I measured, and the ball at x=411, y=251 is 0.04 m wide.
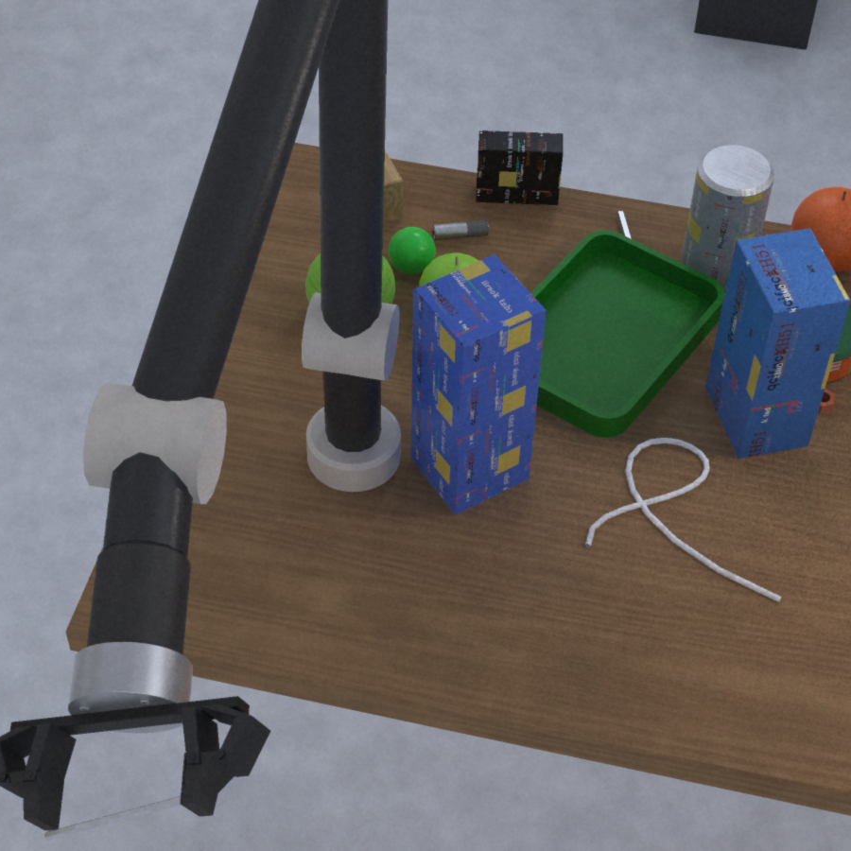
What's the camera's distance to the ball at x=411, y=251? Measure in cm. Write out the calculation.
Physical size ≈ 4.0 cm, as given
Edge pixels: (395, 266), (428, 233)
Size in the image = √((428 − 395)² + (266 − 233)²) = 47 px
Focal length ≈ 1730 px
Depth = focal length × physical size / size in the image = 1730 × 4.0 / 47 = 147.2 cm
